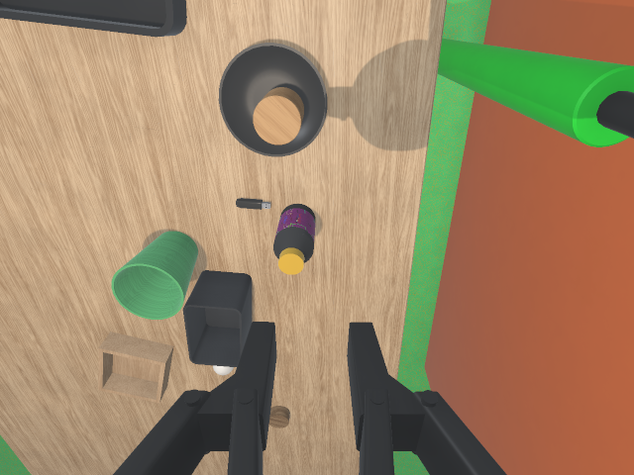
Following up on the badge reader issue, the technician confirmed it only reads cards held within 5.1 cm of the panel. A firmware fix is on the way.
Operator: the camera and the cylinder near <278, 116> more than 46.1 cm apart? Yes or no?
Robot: No.
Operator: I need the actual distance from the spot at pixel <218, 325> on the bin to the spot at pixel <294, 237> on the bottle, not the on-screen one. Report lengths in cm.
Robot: 28.1 cm.
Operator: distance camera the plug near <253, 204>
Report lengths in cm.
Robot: 50.3 cm.
